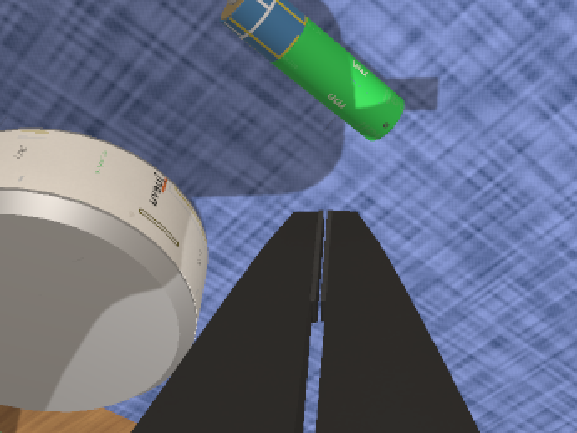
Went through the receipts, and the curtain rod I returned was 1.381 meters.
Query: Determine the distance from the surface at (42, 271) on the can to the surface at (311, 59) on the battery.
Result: ~0.087 meters
